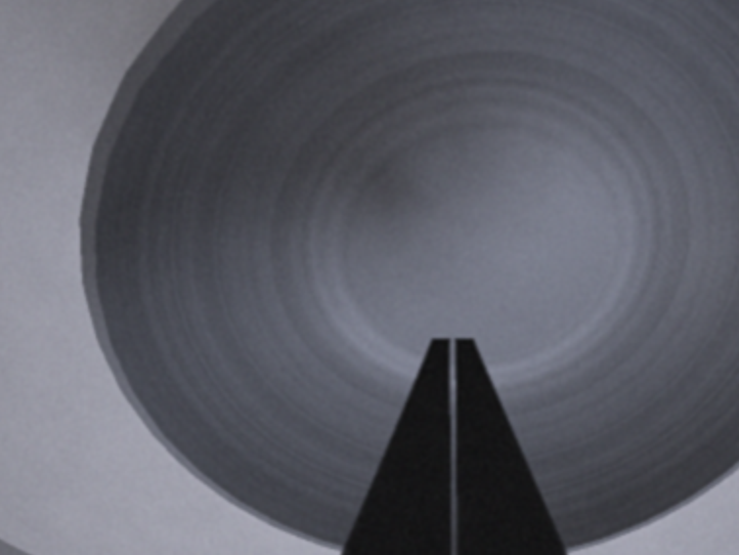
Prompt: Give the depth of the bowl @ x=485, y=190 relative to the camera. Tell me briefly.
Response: 0.099 m or so.

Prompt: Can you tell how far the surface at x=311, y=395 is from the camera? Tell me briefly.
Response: Maybe 0.121 m.

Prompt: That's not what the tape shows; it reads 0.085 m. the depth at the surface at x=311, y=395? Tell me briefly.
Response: That's 0.085 m.

